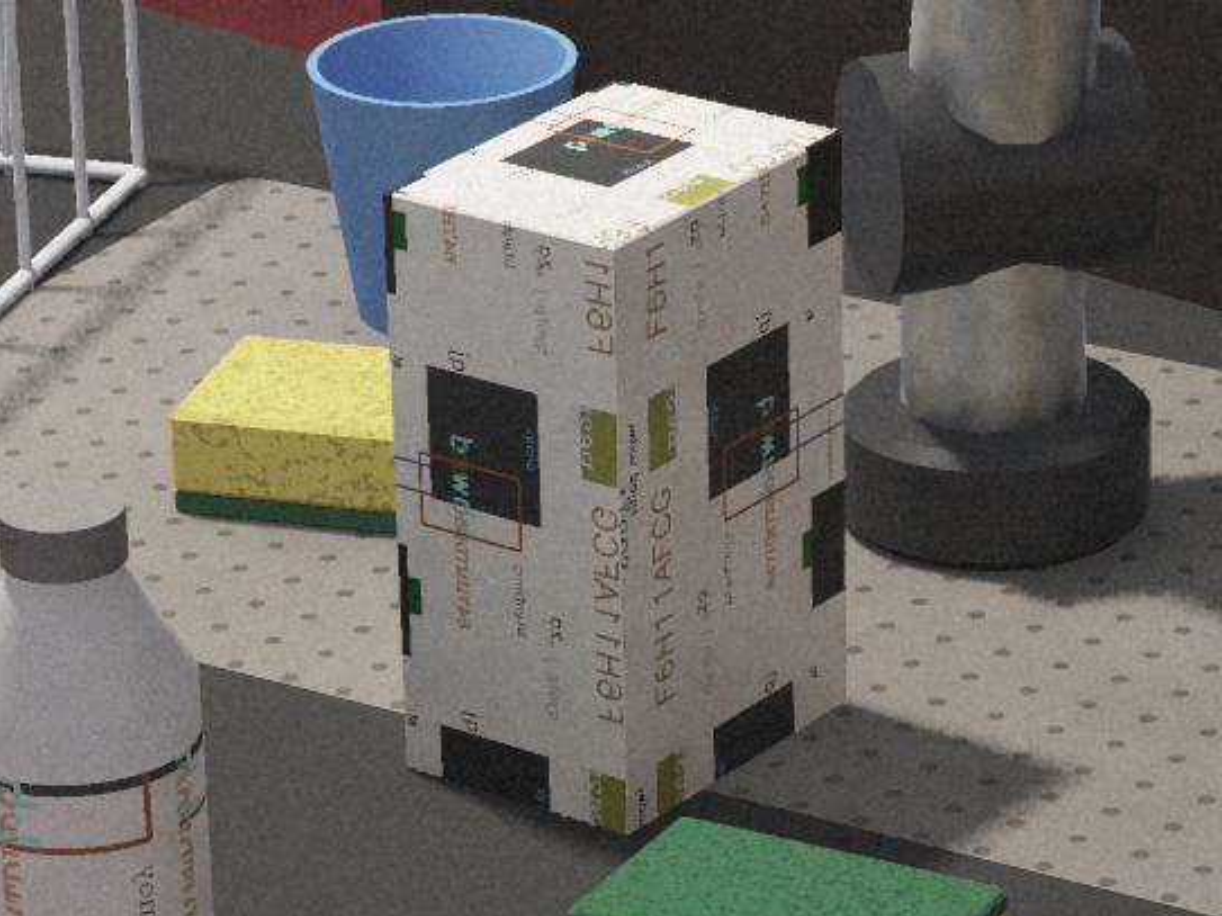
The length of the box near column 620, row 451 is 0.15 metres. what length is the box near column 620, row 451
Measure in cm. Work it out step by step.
Real span ≈ 15.0 cm (given)
So the length is 15.0 cm.
